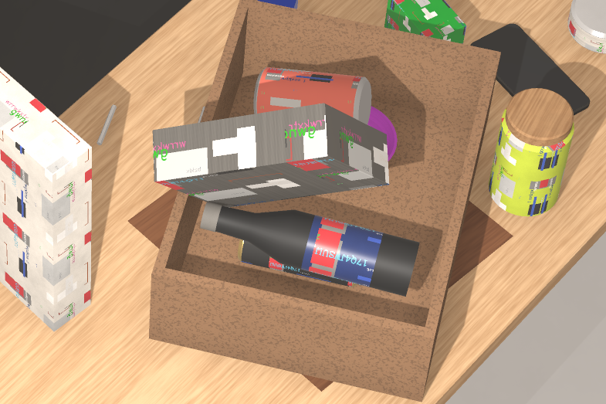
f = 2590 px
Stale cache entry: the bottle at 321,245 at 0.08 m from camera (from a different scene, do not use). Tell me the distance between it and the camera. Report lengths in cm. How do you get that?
Real size: about 23.0 cm
Opposite edges: (203, 214), (412, 269)
Size in pixels = sqrt((412 - 203)^2 + (269 - 214)^2) = 216 px
Distance = focal length * real size / size in pixels = 2590 * 23.0 / 216 = 275.8 cm
